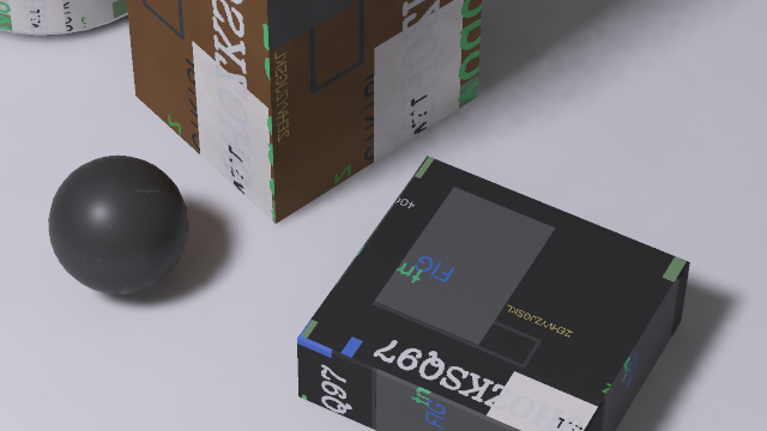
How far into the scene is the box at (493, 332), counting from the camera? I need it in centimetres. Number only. 73.9
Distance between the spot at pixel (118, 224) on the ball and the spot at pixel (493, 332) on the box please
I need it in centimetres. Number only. 10.9
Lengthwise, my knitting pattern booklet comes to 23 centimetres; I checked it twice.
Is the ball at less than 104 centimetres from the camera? Yep
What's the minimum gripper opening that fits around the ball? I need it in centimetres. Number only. 3.9
